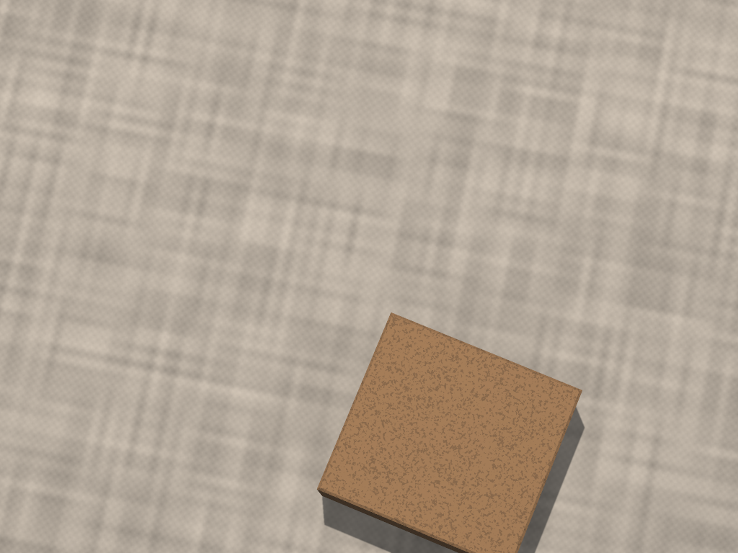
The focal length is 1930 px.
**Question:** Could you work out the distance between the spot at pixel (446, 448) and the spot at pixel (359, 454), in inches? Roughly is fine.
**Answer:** Roughly 1 inch

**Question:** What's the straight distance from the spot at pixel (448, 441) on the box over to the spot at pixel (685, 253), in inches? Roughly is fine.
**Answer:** Roughly 4 inches

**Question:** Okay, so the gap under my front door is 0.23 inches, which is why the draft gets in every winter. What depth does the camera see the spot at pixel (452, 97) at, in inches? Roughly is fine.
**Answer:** Roughly 25 inches

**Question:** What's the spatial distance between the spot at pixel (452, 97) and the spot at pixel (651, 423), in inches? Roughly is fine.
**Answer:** Roughly 5 inches

